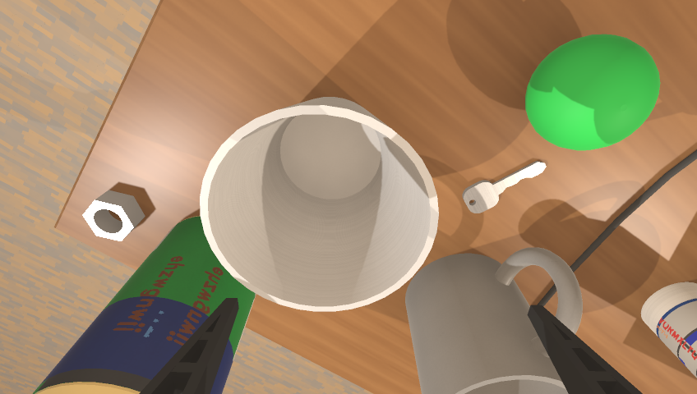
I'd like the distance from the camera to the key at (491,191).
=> 214mm.
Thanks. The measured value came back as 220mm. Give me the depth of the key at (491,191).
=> 220mm.
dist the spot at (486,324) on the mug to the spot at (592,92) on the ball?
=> 121mm.
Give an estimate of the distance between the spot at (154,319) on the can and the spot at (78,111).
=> 1316mm.
